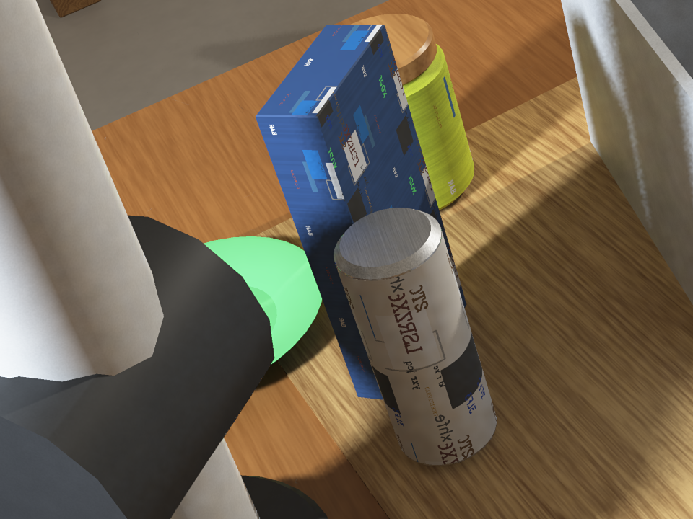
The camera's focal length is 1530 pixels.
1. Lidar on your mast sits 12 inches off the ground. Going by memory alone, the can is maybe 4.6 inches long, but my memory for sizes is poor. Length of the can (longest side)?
5.5 inches
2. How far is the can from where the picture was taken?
28.7 inches
